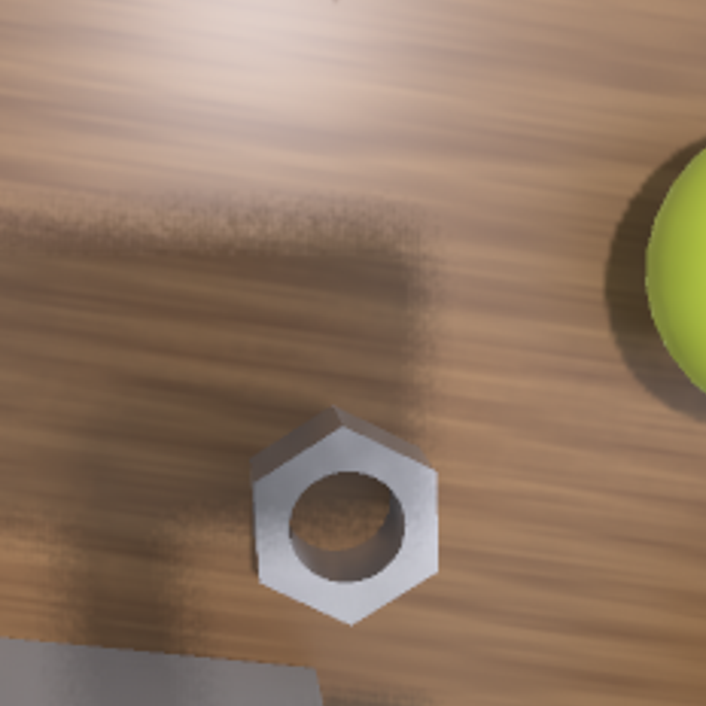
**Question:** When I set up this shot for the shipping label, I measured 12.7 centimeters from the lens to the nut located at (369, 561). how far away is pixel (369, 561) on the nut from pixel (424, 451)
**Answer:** 1.4 centimeters

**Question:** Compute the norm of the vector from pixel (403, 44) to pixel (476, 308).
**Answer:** 2.9 centimeters

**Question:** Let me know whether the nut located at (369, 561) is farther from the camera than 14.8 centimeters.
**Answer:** No

